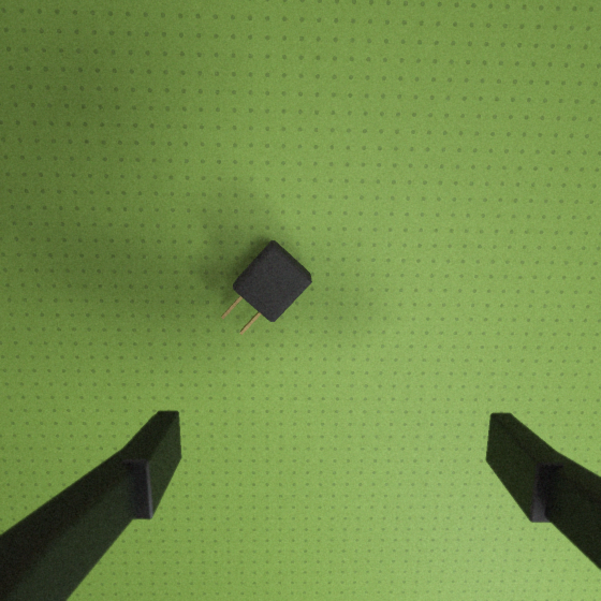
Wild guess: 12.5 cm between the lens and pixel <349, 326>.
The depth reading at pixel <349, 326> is 24.1 cm.
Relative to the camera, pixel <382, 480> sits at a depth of 26.5 cm.
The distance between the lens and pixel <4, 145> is 21.5 cm.
